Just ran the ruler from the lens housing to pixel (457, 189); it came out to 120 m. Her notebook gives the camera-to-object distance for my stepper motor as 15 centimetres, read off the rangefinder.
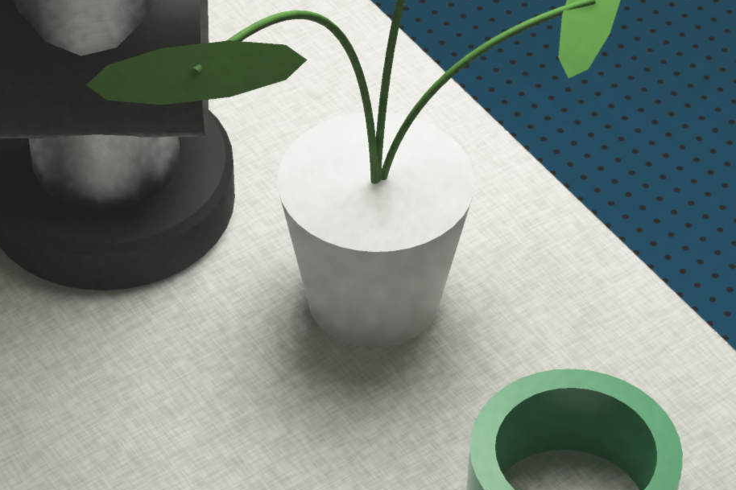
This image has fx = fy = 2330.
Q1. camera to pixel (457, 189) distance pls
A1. About 115 centimetres, going by the photo. Is 120 m a typo?

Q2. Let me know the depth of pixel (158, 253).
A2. Approximately 120.5 centimetres.

